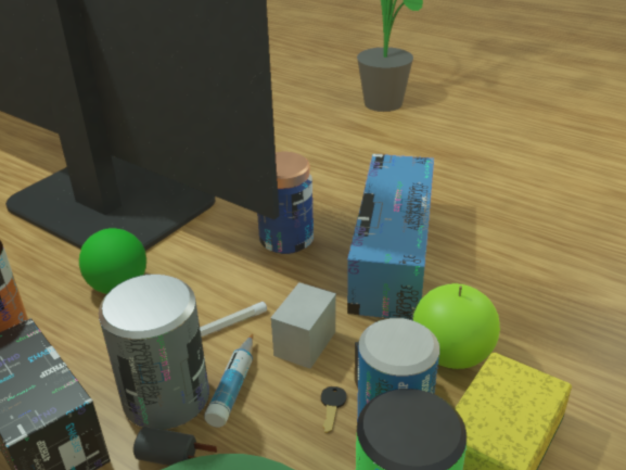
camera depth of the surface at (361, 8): 147.2 cm
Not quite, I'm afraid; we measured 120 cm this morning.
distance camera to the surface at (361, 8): 120 cm
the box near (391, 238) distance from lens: 54.8 cm
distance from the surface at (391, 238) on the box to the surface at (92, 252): 23.6 cm
